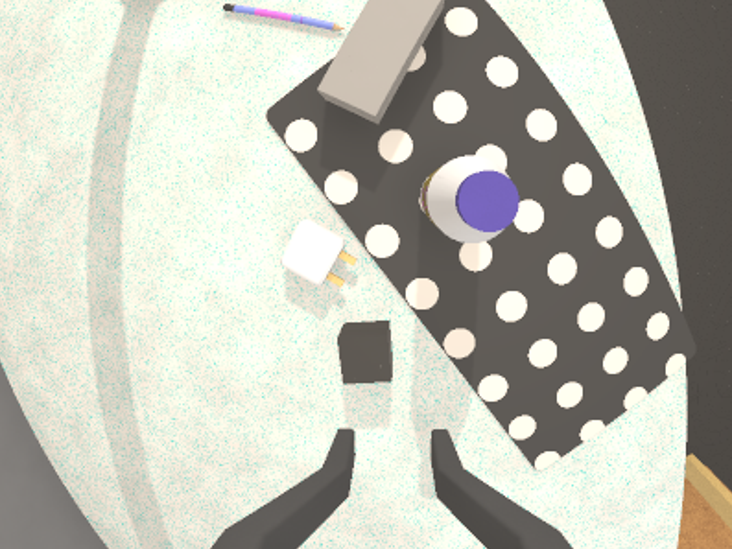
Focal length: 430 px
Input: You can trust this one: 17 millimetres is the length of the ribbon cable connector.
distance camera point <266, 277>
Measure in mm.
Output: 391 millimetres
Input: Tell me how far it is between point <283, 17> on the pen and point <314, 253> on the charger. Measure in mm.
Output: 220 millimetres
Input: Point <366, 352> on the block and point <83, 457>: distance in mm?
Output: 451 millimetres
